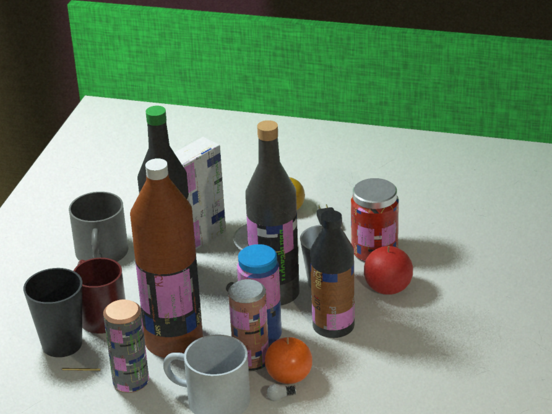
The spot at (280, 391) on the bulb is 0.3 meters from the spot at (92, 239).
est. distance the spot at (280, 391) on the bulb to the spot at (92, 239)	0.3 meters
